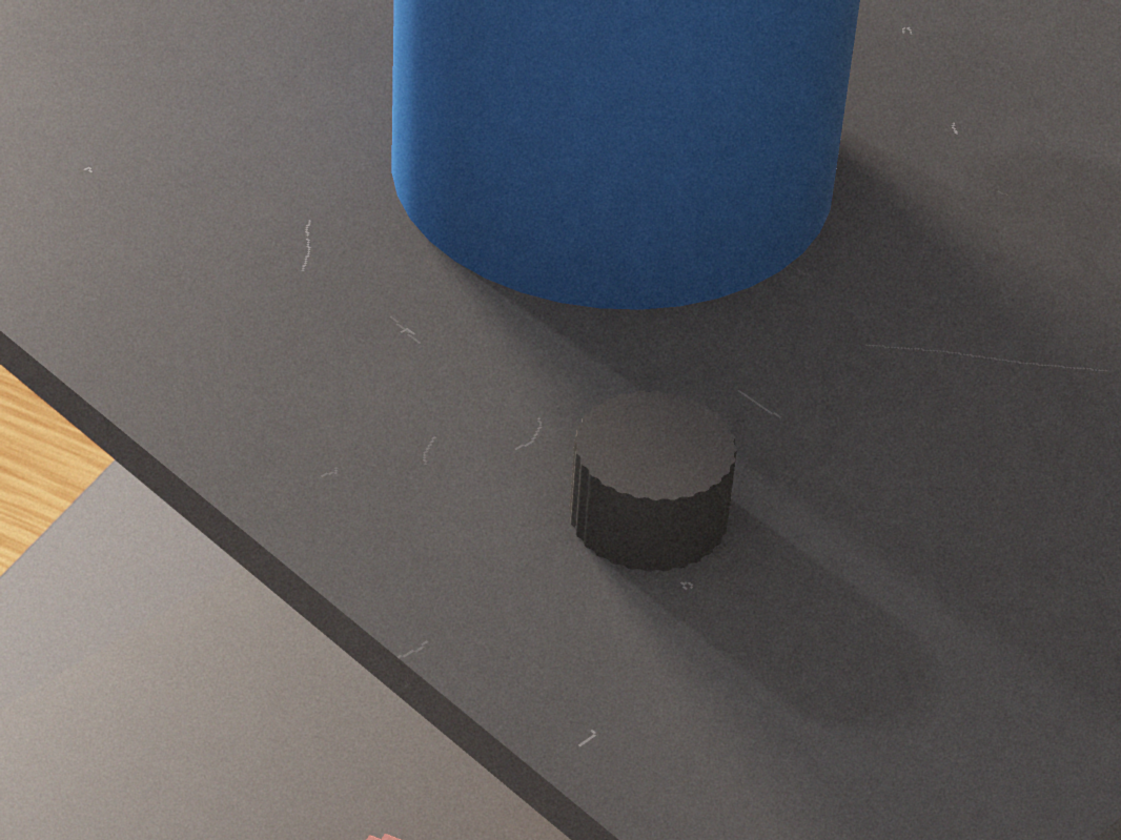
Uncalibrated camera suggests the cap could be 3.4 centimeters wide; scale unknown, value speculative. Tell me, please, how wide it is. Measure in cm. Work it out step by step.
Depth: about 39.2 cm
Opposite edges: (572, 471), (731, 490)
Size in pixels = sqrt((731 - 572)^2 + (490 - 471)^2) = 160 px
Focal length: about 2880 px
Real size = depth * size in pixels / focal length = 39.2 * 160 / 2880 = 2.2 cm
